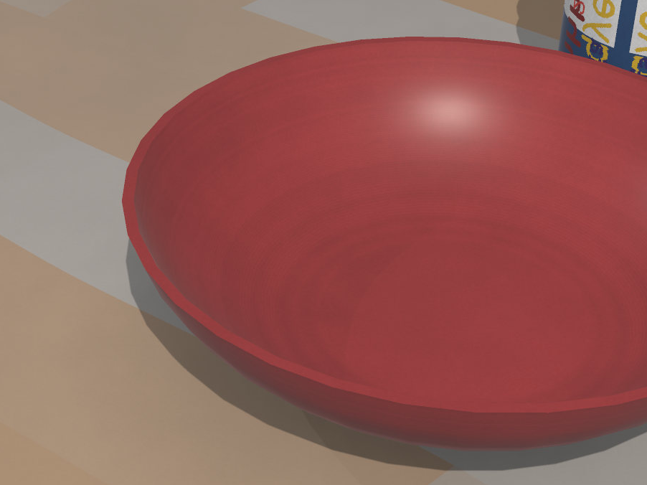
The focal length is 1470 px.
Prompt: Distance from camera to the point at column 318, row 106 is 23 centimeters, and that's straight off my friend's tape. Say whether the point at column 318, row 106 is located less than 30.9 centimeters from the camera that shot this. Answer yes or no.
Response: yes

